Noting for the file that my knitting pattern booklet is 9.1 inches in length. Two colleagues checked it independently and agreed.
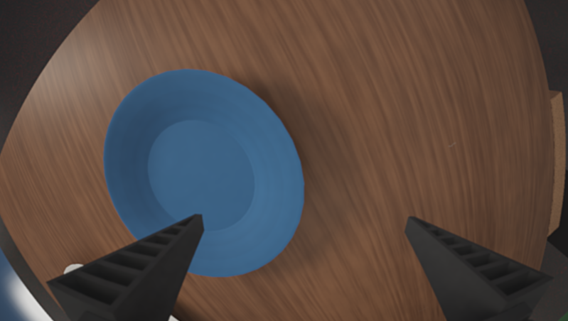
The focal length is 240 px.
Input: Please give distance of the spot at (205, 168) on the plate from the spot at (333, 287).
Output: 6.3 inches
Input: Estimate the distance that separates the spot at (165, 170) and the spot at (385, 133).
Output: 6.7 inches
